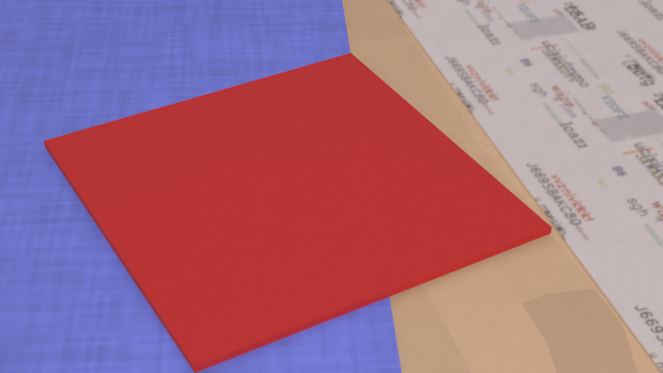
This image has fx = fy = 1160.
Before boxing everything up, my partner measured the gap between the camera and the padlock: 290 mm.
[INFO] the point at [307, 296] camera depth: 282 mm.
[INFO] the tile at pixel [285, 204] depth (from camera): 310 mm.
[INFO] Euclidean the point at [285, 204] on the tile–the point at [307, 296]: 37 mm.
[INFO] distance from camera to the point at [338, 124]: 342 mm.
